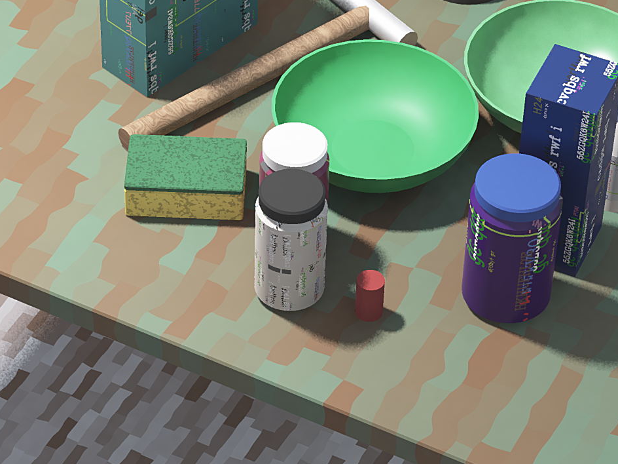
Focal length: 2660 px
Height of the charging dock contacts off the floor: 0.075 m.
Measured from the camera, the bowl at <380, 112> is 2.53 m away.
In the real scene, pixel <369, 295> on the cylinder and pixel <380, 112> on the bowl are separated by 0.27 m, point to point.
